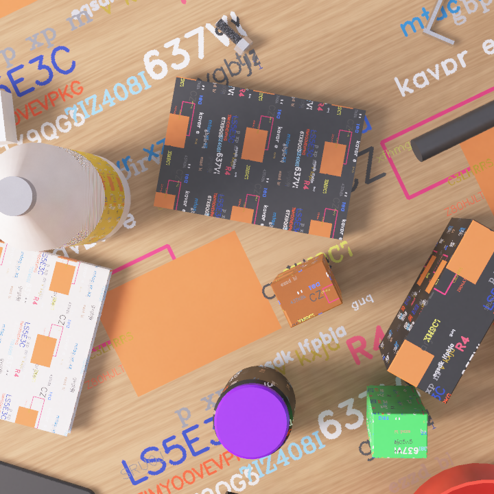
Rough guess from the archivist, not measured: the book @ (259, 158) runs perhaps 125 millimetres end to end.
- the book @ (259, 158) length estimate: 184 millimetres.
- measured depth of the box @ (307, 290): 1159 millimetres.
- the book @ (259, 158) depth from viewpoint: 1316 millimetres.
